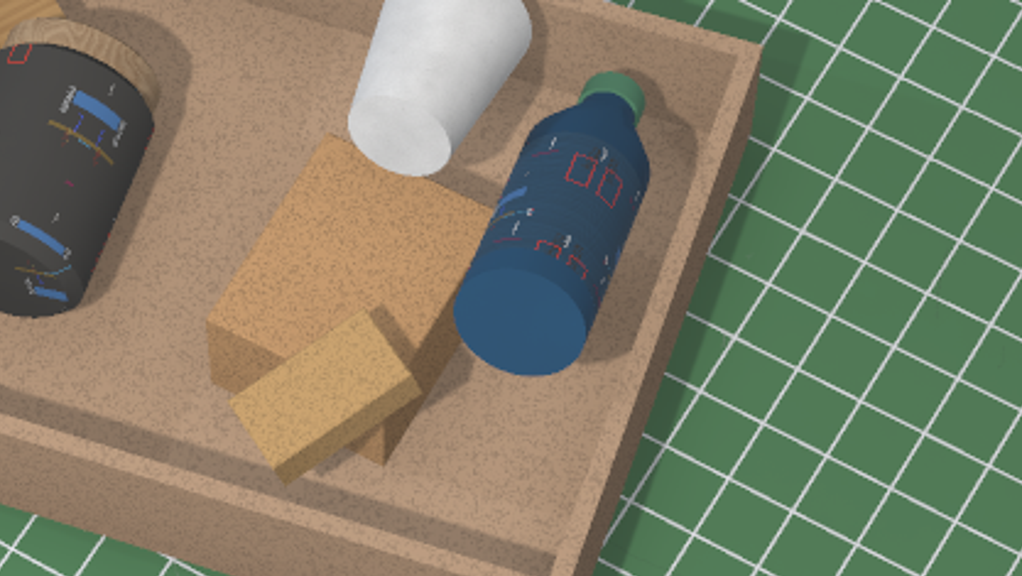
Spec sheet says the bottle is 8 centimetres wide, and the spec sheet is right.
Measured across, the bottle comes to 8 centimetres.
